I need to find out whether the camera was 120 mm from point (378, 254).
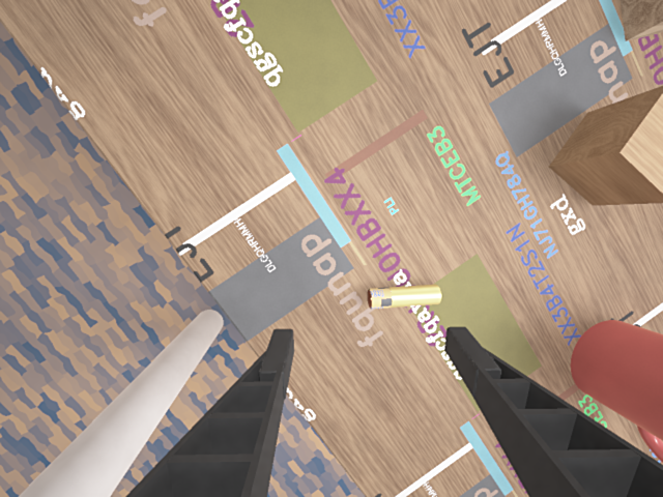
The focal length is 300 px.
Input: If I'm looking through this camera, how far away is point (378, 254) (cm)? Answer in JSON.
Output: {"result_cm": 21.2}
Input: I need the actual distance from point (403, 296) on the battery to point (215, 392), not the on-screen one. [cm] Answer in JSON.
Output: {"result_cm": 106.5}
